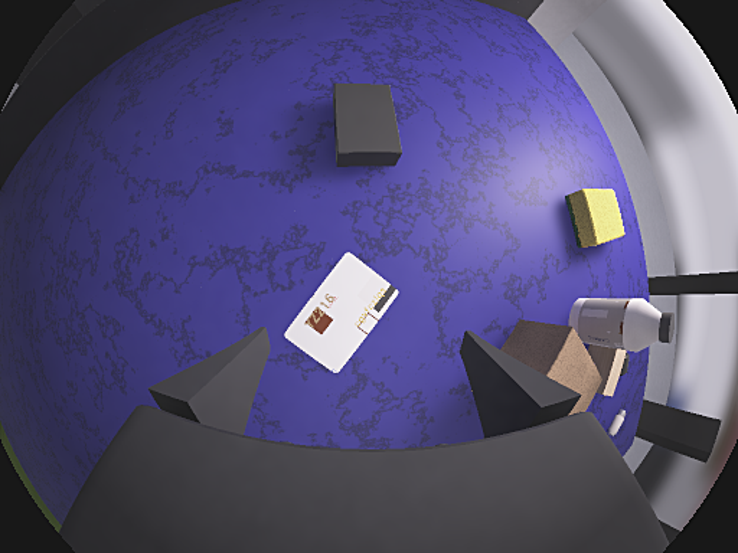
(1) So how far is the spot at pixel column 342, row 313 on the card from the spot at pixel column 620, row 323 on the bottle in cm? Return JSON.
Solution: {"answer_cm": 28.2}
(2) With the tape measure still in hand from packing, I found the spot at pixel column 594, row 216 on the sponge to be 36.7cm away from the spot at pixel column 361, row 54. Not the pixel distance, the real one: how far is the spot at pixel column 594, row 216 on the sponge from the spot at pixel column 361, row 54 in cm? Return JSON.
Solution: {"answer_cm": 36.7}
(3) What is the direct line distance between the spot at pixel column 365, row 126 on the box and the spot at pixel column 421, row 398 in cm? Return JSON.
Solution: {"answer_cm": 25.8}
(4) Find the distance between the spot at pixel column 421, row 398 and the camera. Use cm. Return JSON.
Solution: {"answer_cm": 21.9}
